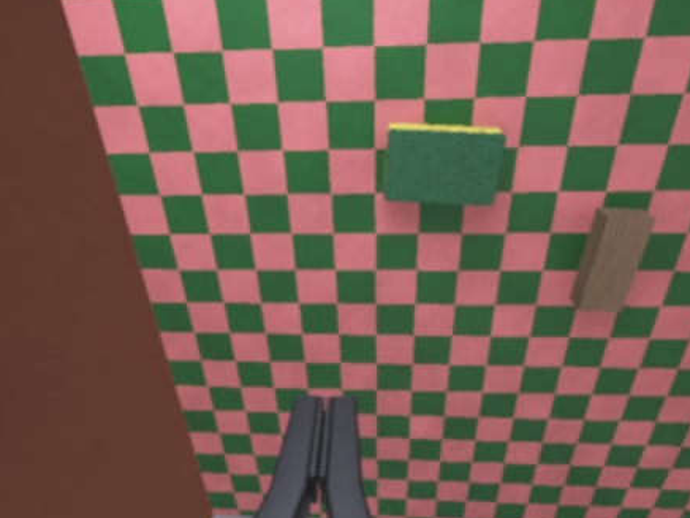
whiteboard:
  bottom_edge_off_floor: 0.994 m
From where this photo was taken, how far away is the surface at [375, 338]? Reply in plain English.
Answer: The camera sees the surface at [375, 338] at a depth of 0.518 m.
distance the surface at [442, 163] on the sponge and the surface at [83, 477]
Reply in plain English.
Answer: Taking depth into account, the surface at [442, 163] on the sponge and the surface at [83, 477] are 2.373 m apart.
